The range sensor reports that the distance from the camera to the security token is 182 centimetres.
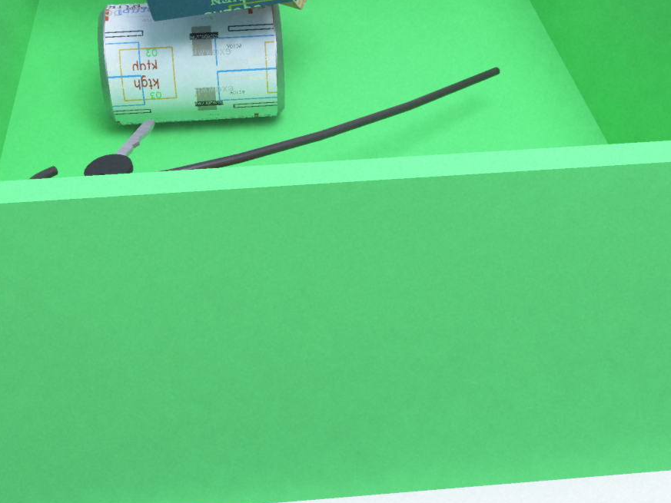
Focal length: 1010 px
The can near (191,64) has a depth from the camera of 60 centimetres.
